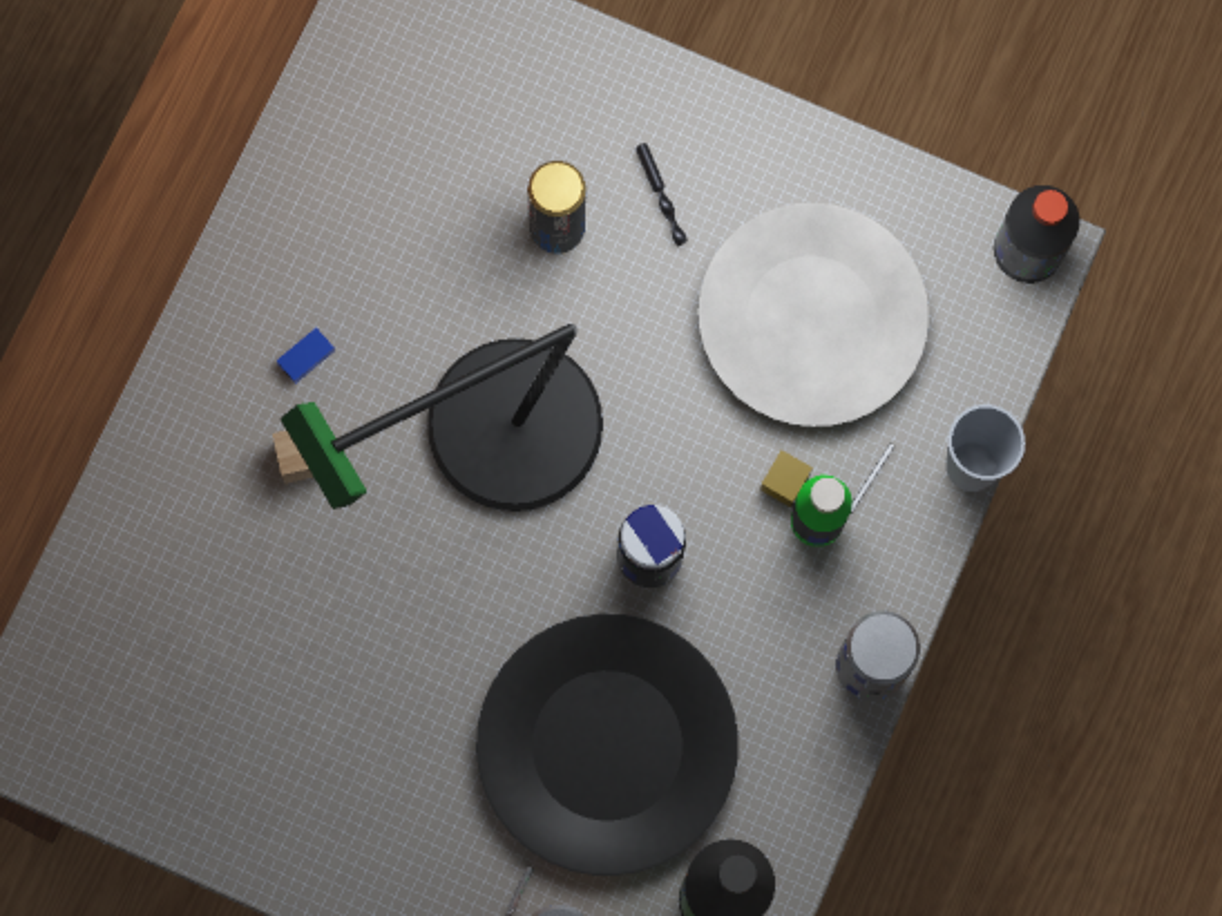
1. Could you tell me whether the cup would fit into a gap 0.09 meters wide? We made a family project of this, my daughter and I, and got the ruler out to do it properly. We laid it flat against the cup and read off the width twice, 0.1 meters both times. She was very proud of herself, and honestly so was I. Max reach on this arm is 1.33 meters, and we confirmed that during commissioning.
no
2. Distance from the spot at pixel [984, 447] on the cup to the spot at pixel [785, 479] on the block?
0.24 meters
